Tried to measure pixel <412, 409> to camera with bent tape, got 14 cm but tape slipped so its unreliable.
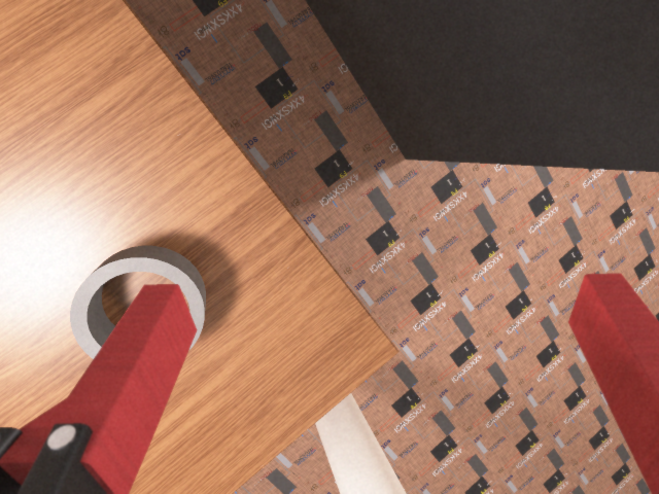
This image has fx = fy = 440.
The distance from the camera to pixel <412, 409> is 135 cm.
